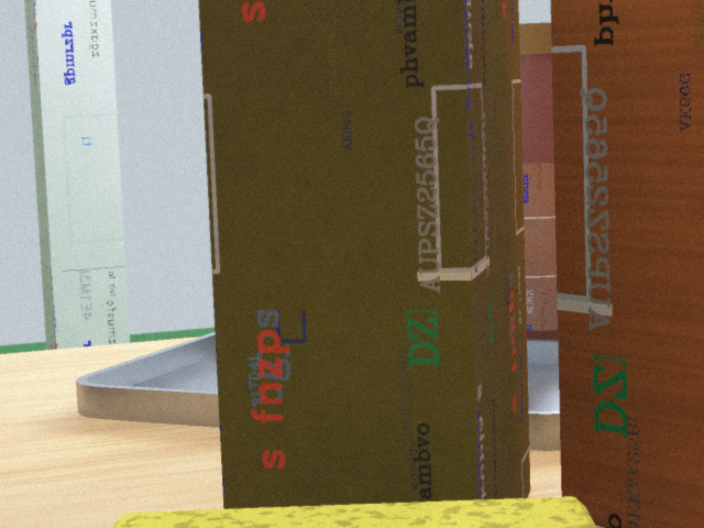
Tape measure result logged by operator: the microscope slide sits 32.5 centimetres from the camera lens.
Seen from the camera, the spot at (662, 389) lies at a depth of 40.3 centimetres.
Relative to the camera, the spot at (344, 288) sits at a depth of 36.9 centimetres.
